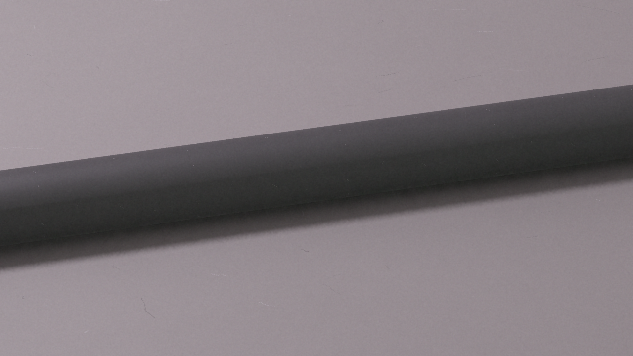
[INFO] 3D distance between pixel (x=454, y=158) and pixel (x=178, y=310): 11 centimetres
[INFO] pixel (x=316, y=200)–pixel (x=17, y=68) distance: 16 centimetres
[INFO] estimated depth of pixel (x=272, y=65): 99 centimetres
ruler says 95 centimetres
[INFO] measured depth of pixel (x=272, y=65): 95 centimetres
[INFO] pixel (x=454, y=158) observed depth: 85 centimetres
